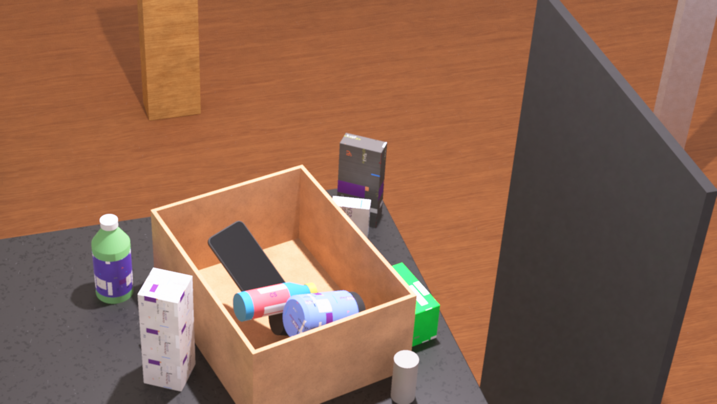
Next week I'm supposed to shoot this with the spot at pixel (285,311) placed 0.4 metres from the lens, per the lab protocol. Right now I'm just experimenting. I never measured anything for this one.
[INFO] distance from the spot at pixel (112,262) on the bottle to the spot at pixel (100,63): 2.24 metres
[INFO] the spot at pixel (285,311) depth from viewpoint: 2.21 metres
